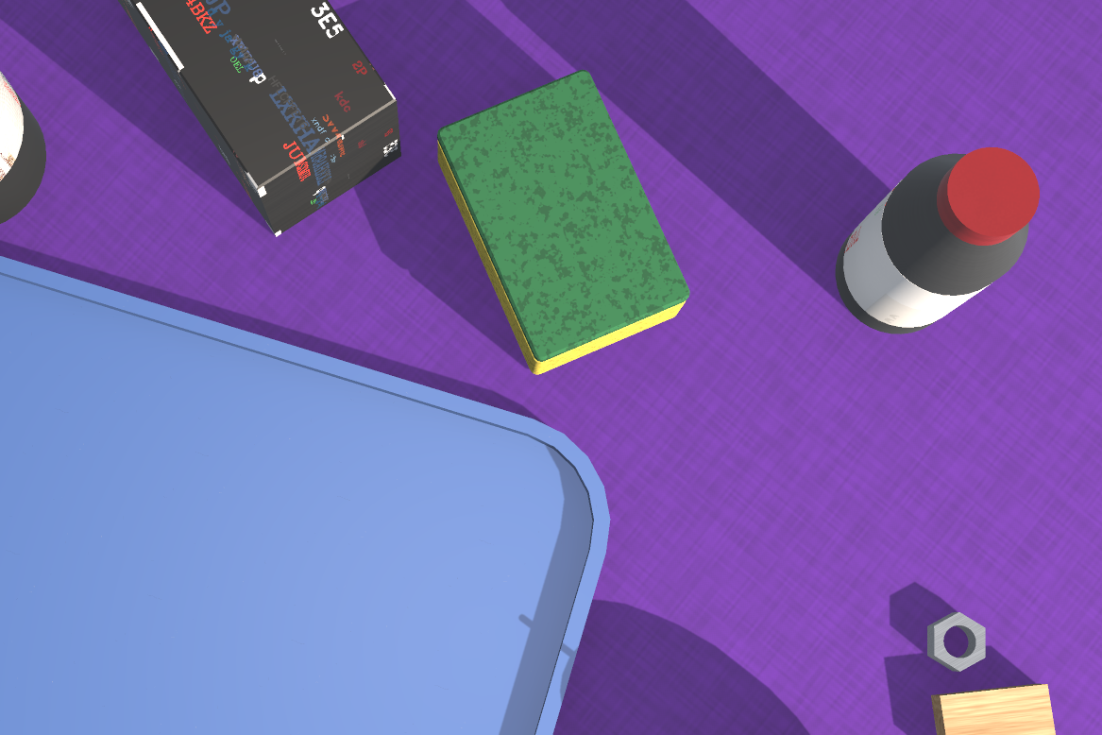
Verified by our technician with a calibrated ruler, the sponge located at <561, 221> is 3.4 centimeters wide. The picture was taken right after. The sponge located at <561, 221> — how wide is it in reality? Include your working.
True size ≈ 3.4 cm (your figure)
So the width is 3.4 cm.
